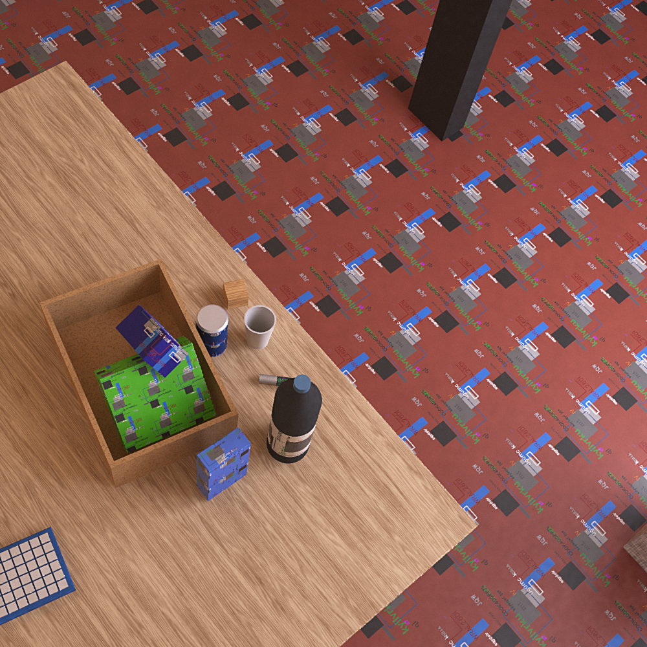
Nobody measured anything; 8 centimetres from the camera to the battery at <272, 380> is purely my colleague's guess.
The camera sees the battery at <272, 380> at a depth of 200 centimetres.
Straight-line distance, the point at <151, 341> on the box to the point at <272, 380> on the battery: 30 centimetres.
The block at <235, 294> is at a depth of 206 centimetres.
